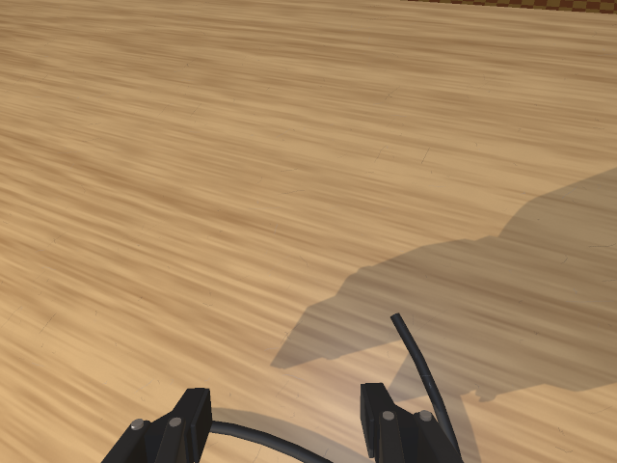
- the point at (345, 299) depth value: 8.3 inches
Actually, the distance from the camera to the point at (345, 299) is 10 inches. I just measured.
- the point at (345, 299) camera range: 10 inches
